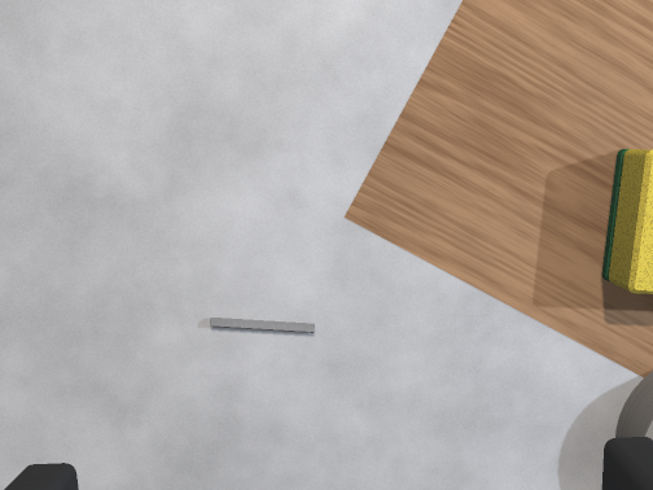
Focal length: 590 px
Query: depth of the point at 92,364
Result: 0.3 m
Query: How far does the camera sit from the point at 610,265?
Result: 0.289 m
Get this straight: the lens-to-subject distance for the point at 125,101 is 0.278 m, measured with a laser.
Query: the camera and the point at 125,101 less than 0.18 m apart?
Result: nope
